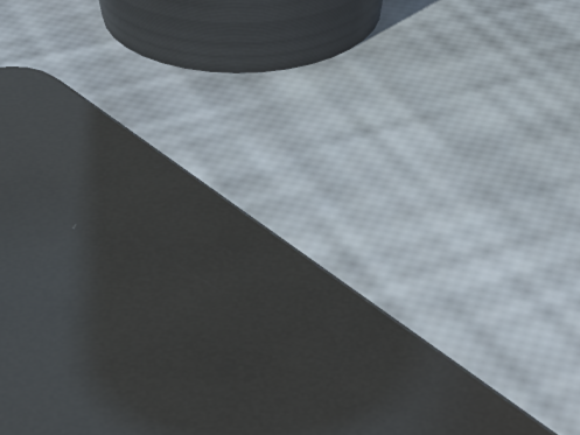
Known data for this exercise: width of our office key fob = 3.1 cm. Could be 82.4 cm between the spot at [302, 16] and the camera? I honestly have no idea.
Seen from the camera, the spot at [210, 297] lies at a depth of 19.5 cm.
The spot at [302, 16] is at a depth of 26 cm.
